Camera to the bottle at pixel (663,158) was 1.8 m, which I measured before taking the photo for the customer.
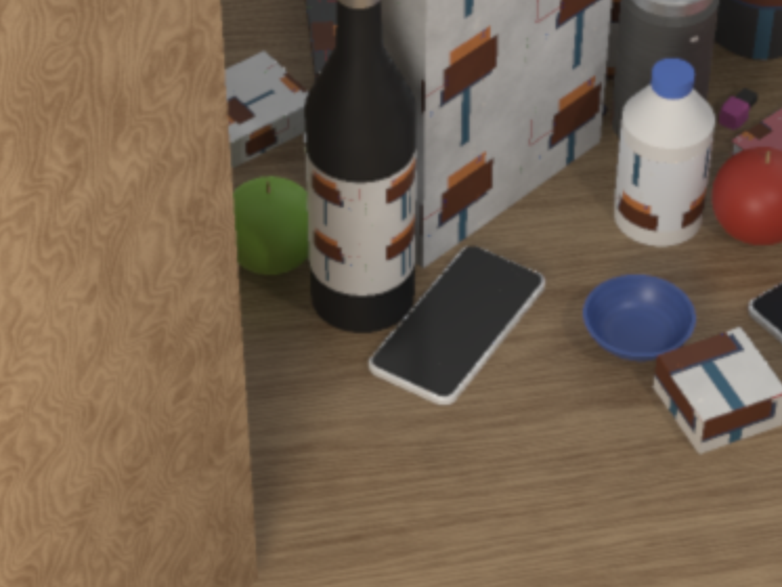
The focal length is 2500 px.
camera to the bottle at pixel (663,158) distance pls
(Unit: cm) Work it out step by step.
Distance from the camera = 180.0 cm, as given
No estimate is needed, so the answer is 180.0 cm.
